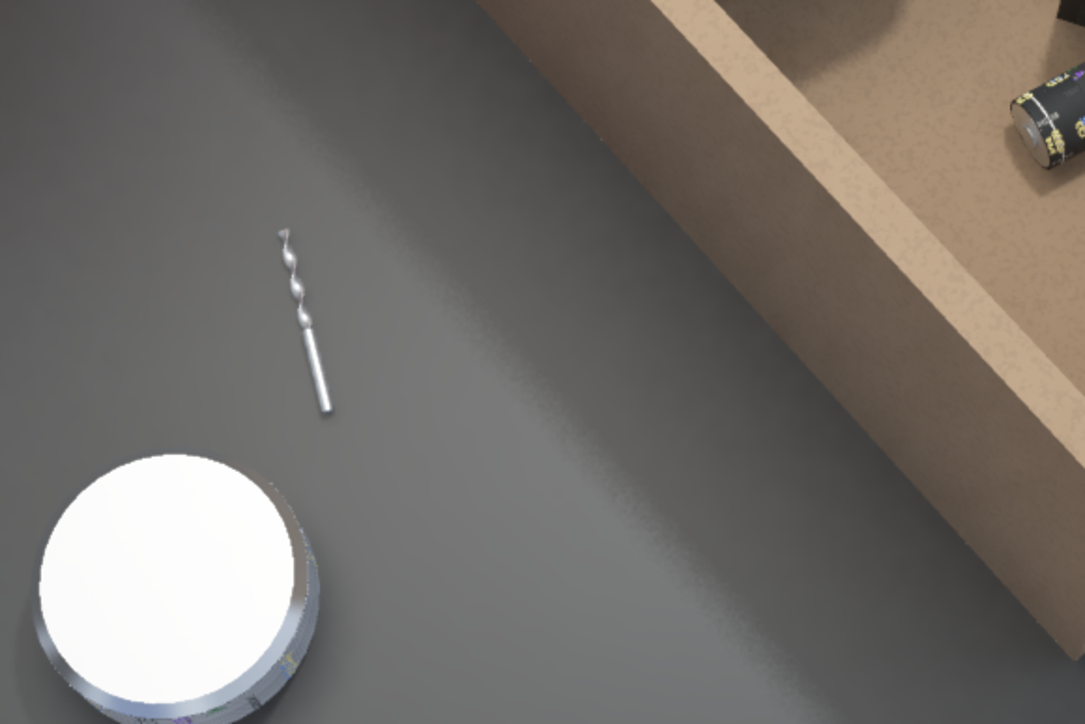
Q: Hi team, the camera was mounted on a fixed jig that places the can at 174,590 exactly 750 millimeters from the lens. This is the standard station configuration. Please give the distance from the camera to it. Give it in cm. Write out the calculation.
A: Depth = 75.0 cm (given)
No estimate is needed, so the answer is 75.0 cm.
